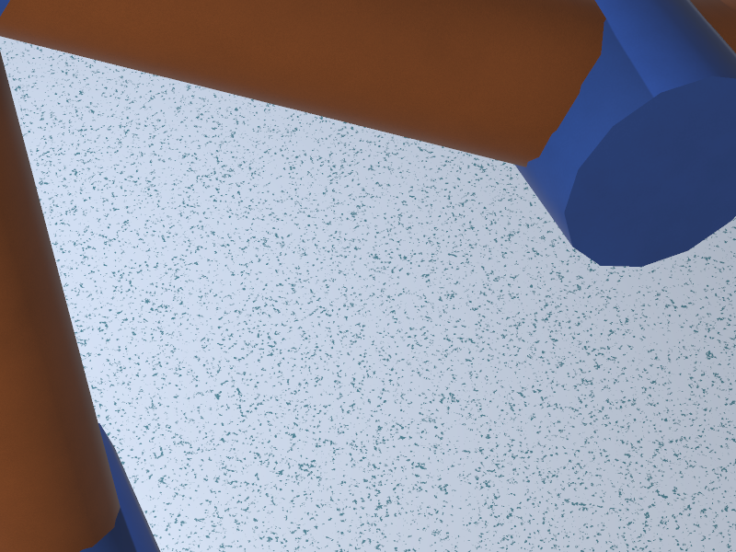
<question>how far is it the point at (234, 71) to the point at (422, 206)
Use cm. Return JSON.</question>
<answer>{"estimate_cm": 67.9}</answer>
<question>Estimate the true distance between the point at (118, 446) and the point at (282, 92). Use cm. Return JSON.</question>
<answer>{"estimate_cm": 55.7}</answer>
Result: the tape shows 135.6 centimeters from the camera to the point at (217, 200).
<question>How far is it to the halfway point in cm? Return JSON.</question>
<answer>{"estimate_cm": 67.8}</answer>
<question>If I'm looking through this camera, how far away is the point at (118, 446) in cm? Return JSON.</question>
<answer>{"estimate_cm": 121.1}</answer>
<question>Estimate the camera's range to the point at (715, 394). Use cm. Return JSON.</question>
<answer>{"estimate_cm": 123.2}</answer>
